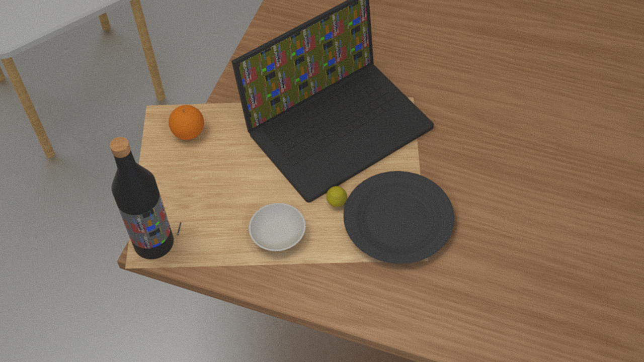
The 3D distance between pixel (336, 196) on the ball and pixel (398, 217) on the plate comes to 0.12 meters.
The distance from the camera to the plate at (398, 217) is 1.72 meters.
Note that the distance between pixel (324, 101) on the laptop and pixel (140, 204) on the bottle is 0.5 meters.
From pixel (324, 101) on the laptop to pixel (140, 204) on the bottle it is 0.5 meters.
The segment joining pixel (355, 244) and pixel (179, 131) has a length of 0.43 meters.
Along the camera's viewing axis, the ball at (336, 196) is 1.71 meters out.
